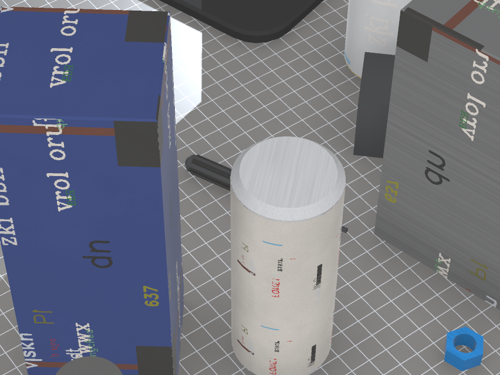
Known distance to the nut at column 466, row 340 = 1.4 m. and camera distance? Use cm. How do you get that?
Depth ≈ 140.0 cm (as stated)
Answer: 140.0 cm
